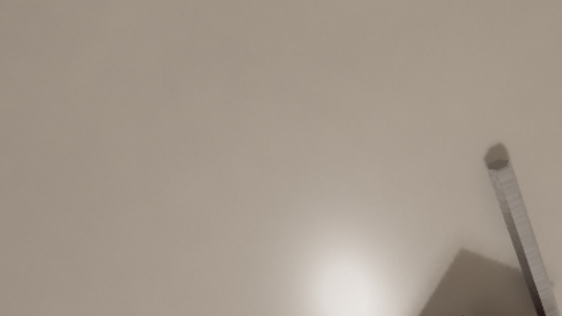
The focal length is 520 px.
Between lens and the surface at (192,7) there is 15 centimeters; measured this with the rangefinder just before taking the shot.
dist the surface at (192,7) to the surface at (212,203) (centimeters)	6.2
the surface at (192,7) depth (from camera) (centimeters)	15
